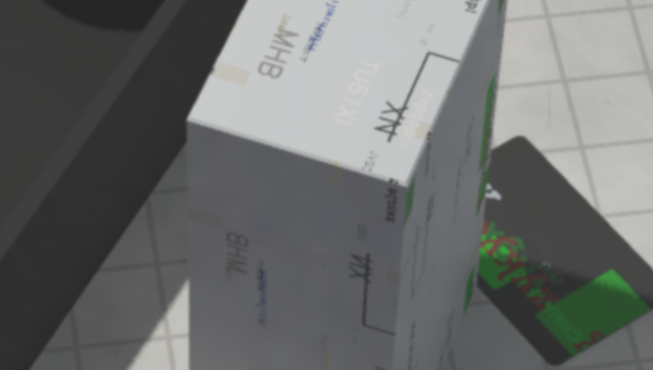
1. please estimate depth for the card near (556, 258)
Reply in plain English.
The depth of the card near (556, 258) is 1110 millimeters.
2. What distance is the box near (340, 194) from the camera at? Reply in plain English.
Along the camera's viewing axis, the box near (340, 194) is 923 millimeters out.
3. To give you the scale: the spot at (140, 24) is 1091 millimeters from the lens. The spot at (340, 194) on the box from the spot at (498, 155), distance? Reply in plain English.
In the real scene, the spot at (340, 194) on the box and the spot at (498, 155) are separated by 207 millimeters, point to point.
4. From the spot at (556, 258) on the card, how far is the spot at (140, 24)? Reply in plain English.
The distance from the spot at (556, 258) on the card to the spot at (140, 24) is 166 millimeters.
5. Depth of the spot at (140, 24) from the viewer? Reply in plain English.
In camera coordinates, the spot at (140, 24) has a depth of 1091 millimeters.
